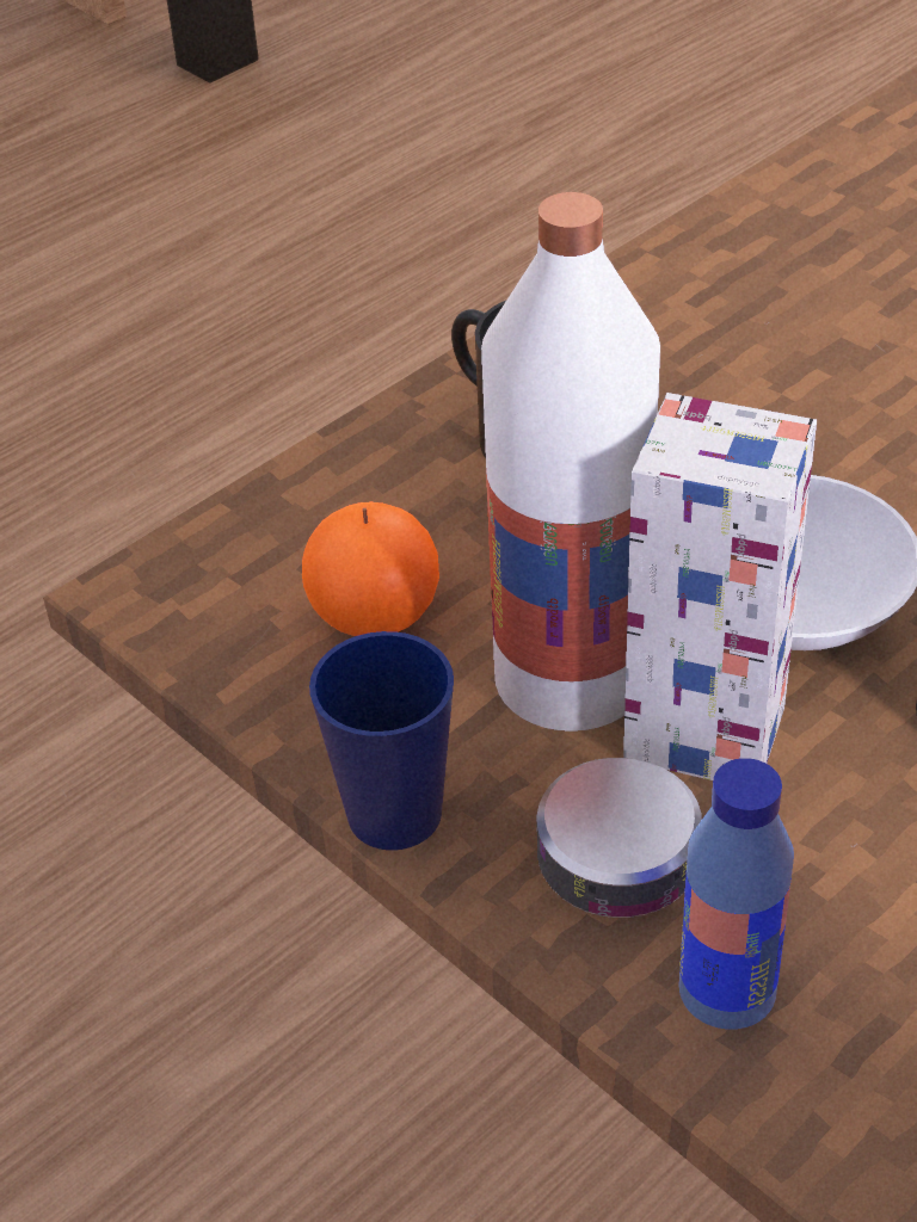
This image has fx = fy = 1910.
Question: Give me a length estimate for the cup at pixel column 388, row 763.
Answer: Roughly 116 millimeters at its longest.

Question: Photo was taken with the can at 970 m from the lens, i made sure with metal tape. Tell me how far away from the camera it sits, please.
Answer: It looks closer to 973 millimeters, so I'd double-check that 970 m.

